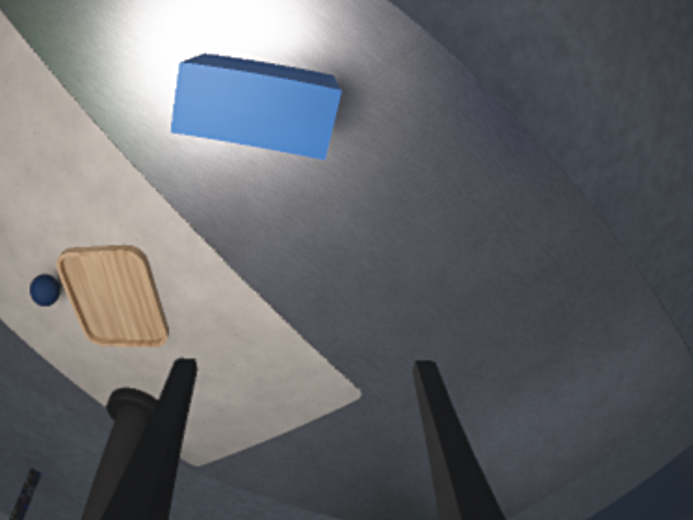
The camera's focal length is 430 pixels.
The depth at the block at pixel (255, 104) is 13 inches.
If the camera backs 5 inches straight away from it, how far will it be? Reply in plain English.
It works out to 18 inches.
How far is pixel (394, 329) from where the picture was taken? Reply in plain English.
The depth is 23.6 inches.
